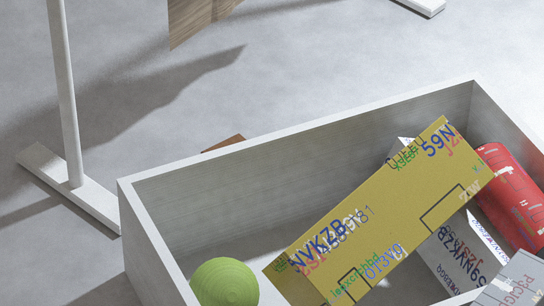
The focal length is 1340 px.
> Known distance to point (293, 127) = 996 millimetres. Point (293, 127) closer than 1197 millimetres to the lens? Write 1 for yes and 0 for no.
1
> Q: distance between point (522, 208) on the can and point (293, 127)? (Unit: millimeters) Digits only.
179
